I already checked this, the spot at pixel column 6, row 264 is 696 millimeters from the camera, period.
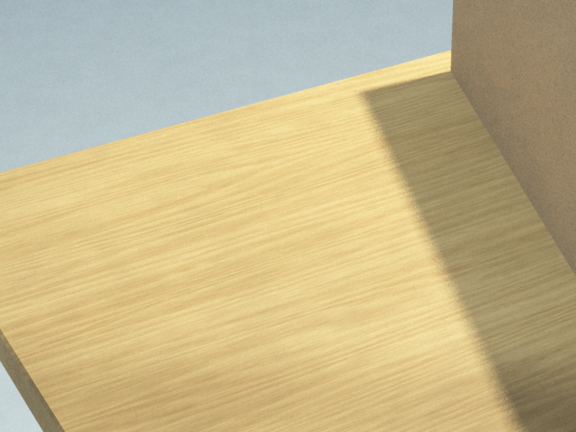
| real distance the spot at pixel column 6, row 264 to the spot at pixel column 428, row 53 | 1437 millimeters |
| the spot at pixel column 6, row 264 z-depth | 696 millimeters |
